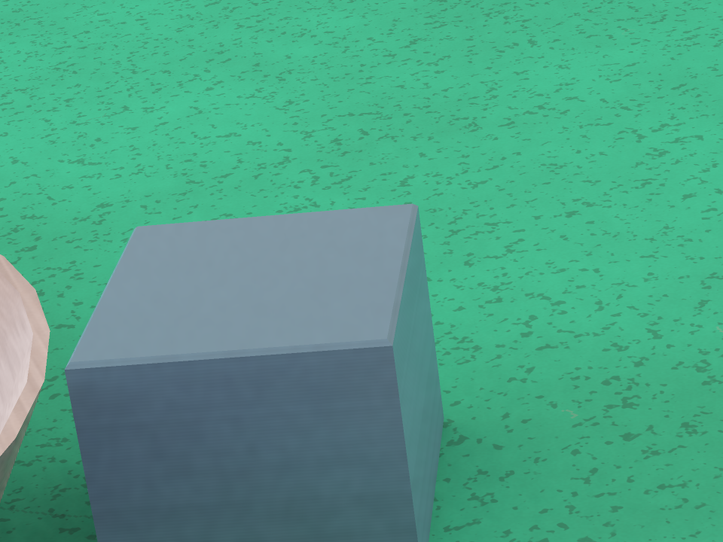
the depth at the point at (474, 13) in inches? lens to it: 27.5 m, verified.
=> I think there's been a mix-up: it looks like 27.5 inches, not 27.5 m.
